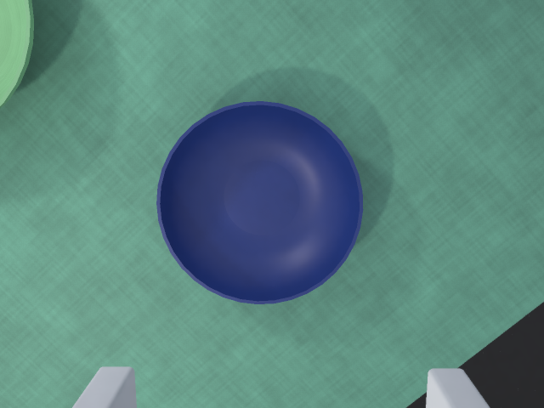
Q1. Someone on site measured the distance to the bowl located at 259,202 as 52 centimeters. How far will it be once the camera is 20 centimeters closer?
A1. 32 centimeters

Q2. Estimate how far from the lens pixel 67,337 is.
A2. 56.2 centimeters

